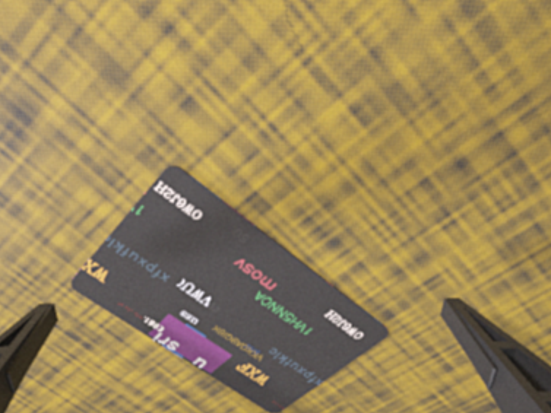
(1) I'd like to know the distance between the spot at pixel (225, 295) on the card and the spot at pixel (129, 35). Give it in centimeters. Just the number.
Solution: 7.7
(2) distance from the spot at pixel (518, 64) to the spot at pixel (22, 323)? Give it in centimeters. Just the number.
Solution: 13.2
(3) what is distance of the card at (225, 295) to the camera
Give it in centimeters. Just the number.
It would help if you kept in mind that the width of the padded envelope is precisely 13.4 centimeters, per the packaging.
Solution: 12.3
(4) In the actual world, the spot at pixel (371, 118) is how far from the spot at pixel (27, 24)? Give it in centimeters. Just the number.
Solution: 8.4
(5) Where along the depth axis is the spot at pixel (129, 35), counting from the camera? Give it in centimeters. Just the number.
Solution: 8.8
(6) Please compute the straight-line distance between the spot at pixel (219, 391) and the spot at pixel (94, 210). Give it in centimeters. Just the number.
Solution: 7.9
